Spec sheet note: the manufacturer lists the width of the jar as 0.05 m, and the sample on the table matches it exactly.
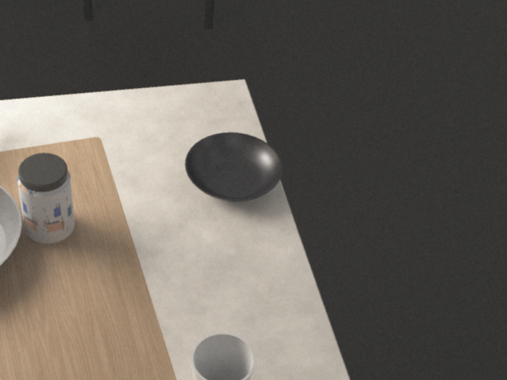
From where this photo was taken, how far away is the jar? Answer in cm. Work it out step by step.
True size ≈ 5.0 cm, as given
Endpoints: (20, 201), (71, 195)
Size in pixels = sqrt((71 - 20)^2 + (201 - 195)^2) = 51 px
Focal length ≈ 940 px
Depth = focal length * true size / size in pixels = 940 * 5.0 / 51 = 92.2 cm
